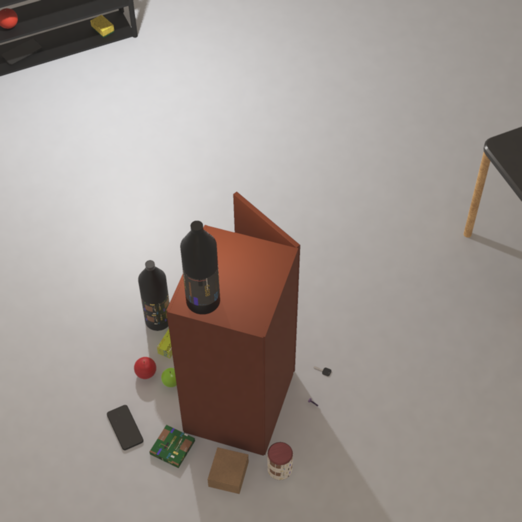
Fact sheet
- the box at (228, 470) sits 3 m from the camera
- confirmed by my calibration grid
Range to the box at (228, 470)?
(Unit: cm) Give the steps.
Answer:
Depth ≈ 300.0 cm (as stated)
Answer: 300.0 cm
